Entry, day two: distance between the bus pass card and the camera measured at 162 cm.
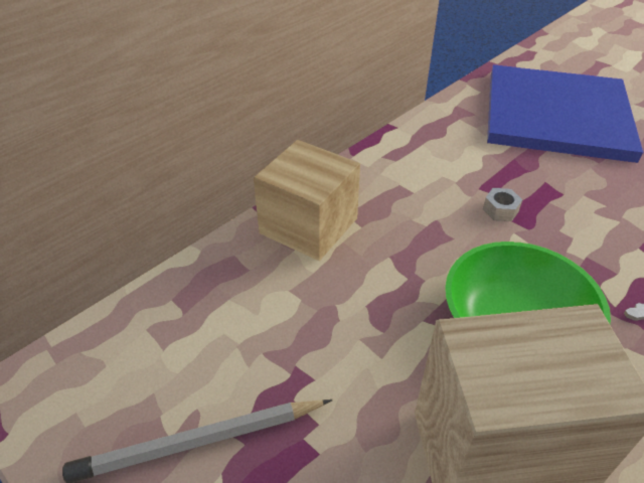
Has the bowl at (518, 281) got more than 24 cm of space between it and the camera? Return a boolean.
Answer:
True
